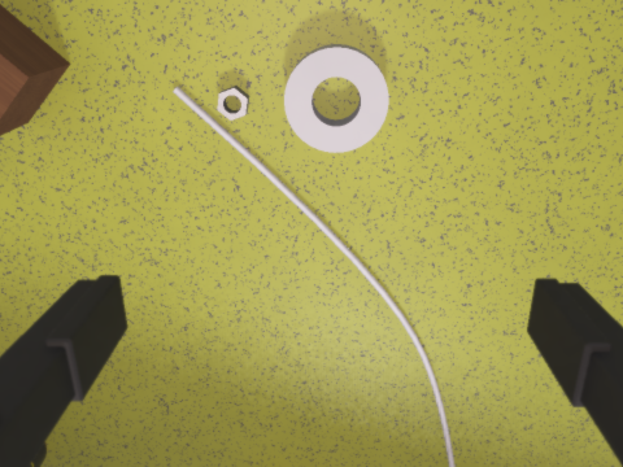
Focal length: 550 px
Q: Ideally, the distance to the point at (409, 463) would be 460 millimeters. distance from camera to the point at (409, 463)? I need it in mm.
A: about 512 millimeters
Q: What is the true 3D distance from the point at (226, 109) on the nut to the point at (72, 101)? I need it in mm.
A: about 110 millimeters
